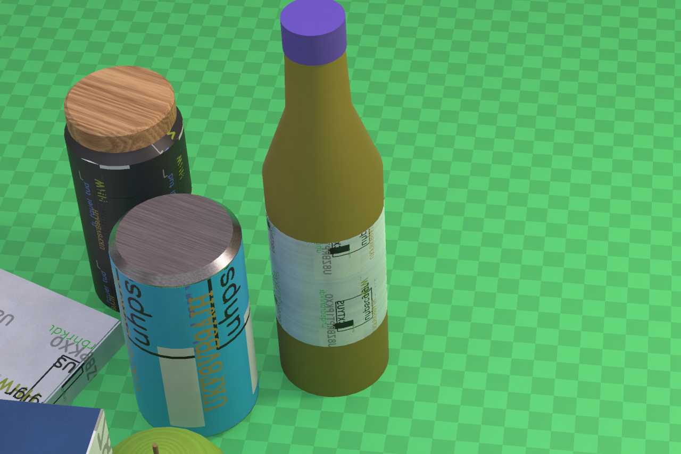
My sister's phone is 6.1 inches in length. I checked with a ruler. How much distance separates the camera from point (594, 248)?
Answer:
39.1 inches
